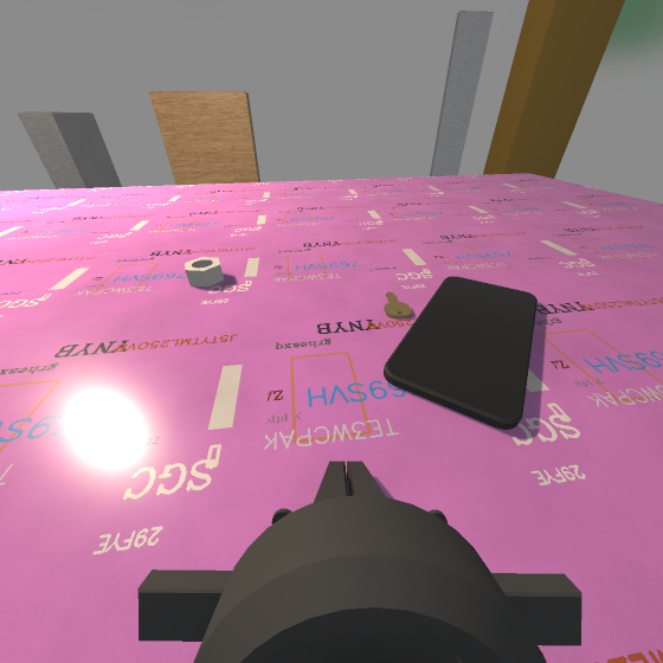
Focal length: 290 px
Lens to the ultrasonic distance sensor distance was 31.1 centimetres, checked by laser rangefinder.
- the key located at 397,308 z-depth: 24.4 centimetres
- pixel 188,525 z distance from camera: 11.8 centimetres
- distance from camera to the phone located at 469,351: 19.1 centimetres
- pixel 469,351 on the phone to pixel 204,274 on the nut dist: 23.7 centimetres
